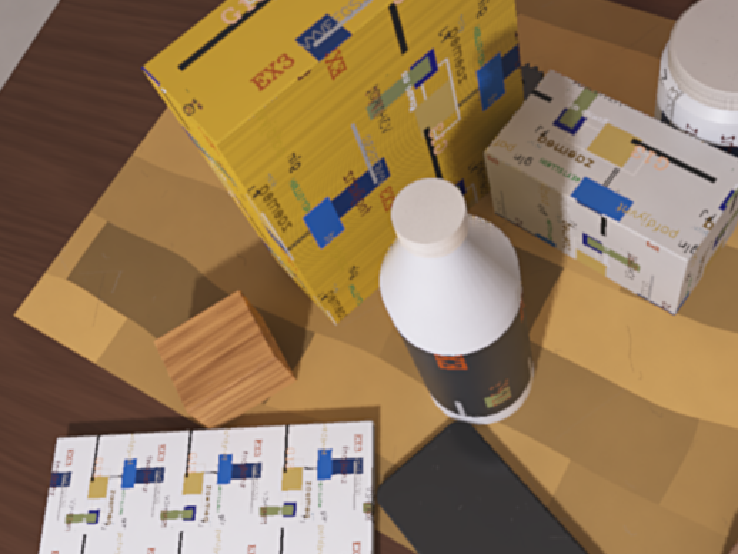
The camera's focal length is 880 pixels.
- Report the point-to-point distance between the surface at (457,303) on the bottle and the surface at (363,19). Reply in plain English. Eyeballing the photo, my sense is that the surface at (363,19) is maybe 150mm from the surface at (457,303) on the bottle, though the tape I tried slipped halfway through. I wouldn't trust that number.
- They're about 132mm apart.
